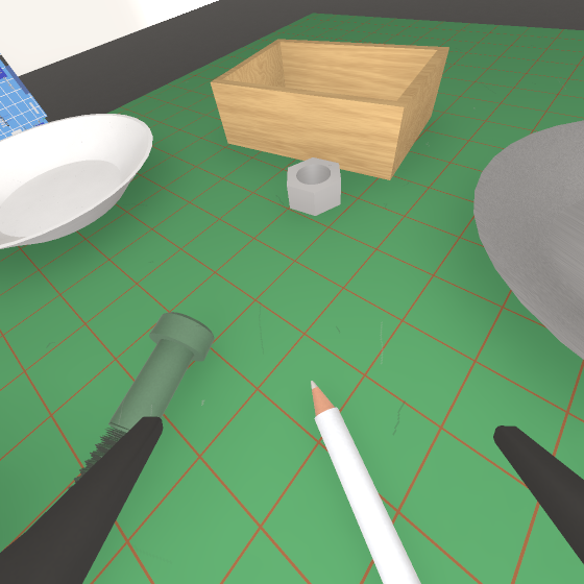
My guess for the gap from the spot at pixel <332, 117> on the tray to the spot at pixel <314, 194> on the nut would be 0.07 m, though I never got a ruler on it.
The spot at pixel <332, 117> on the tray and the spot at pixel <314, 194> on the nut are 0.056 m apart.
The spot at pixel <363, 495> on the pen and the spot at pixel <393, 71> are 0.268 m apart.
